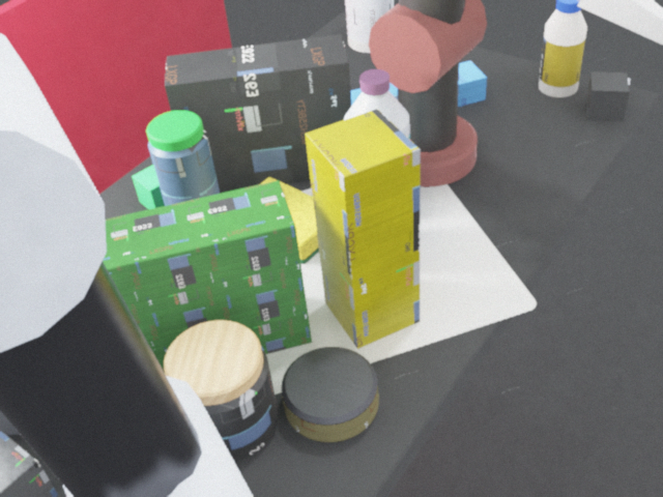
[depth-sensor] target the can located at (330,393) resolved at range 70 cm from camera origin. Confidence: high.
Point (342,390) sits 70.2 cm from the camera.
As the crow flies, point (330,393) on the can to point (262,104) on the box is 35.6 cm.
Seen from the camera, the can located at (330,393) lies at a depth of 70 cm.
